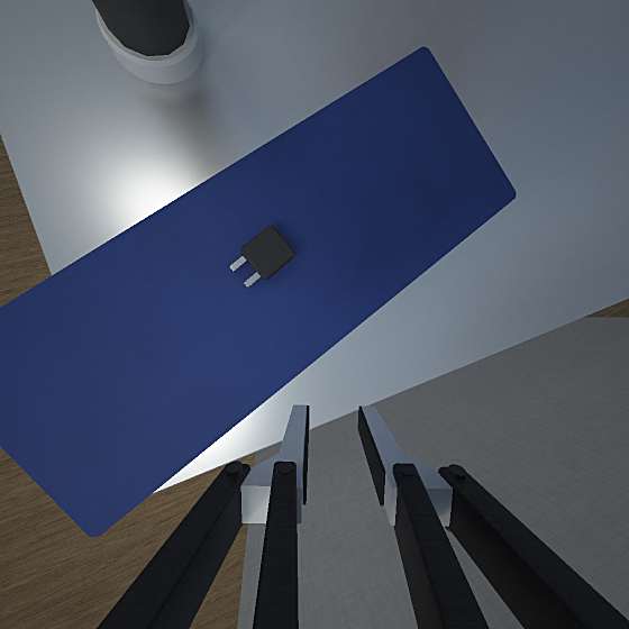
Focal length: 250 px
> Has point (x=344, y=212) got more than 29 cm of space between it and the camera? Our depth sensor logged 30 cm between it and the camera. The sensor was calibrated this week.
Yes
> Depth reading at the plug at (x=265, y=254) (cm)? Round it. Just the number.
26
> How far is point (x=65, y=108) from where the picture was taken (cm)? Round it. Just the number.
25
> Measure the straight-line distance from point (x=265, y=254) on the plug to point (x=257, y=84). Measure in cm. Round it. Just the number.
20
